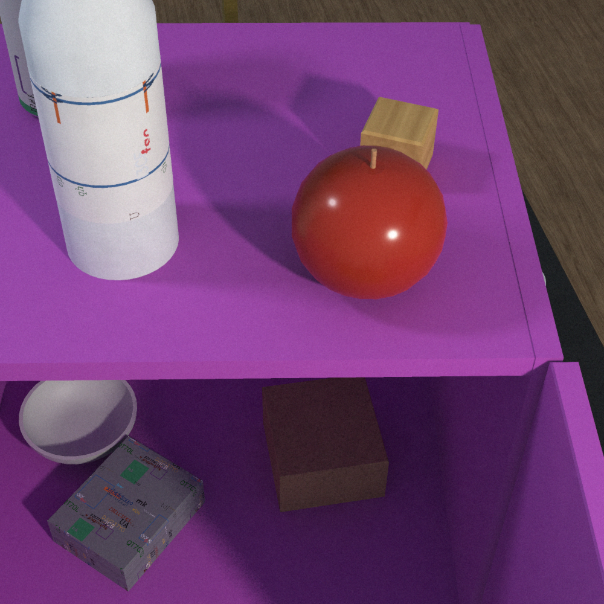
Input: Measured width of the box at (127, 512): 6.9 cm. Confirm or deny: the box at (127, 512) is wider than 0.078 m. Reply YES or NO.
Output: NO
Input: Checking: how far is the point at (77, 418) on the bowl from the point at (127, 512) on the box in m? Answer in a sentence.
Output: The point at (77, 418) on the bowl and the point at (127, 512) on the box are 0.088 m apart.
